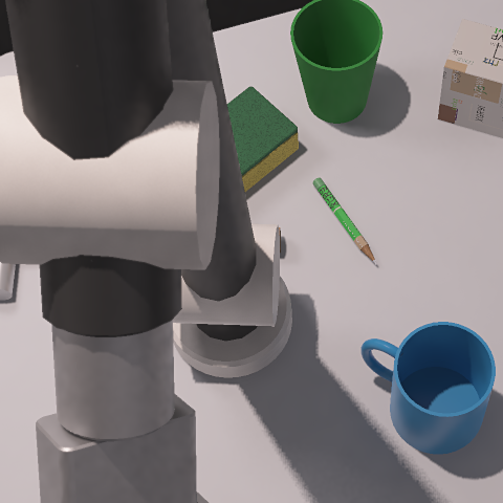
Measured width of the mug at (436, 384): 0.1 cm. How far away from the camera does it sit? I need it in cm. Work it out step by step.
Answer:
0.1 cm can't be right, so I'll go by the picture.
Actual span ≈ 10.3 cm
Edge pixels: (390, 405), (493, 358)
Span in the image = √((493 − 390)² + (405 − 358)²) = 113 px
Focal length ≈ 1260 px
Distance from the camera = focal length × actual span / span in the image = 1260 × 10.3 / 113 = 114.8 cm
